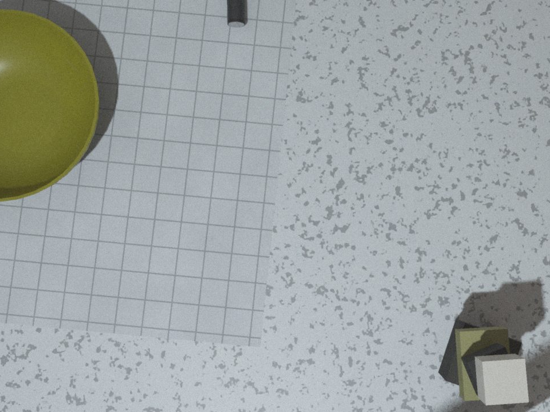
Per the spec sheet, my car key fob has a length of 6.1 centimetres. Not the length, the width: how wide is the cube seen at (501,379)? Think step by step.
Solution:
Distance from the camera ≈ 57.0 cm
Edges: (477, 381), (526, 377)
Apparent size = √((526 - 477)² + (381 - 377)²) = 49 px
Focal length ≈ 720 px
Real size = distance from the camera × apparent size / focal length = 57.0 × 49 / 720 = 3.9 cm
